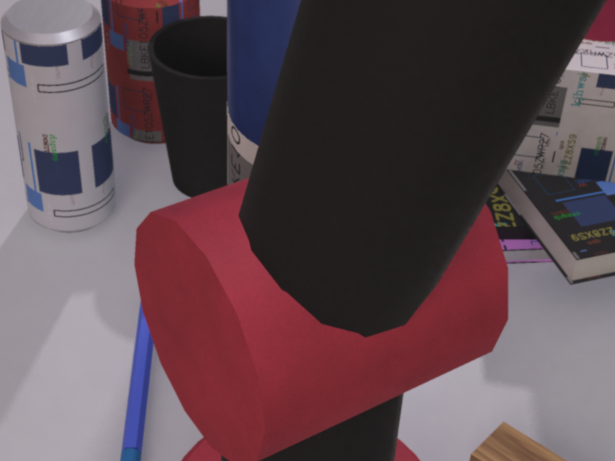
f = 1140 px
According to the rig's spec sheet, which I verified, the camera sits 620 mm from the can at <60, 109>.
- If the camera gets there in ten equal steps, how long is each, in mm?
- 62 mm
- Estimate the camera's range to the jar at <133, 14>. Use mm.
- about 687 mm
